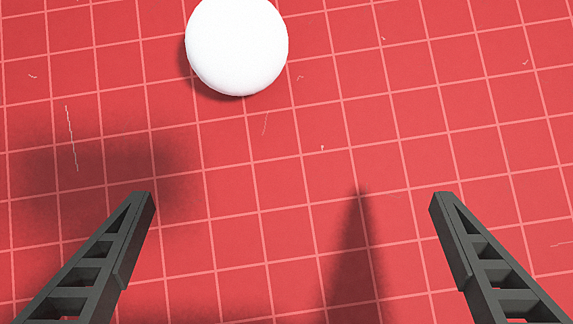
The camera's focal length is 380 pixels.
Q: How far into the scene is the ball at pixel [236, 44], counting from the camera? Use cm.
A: 14 centimeters.
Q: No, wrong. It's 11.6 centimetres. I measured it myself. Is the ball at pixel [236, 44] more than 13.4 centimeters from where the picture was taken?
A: No.
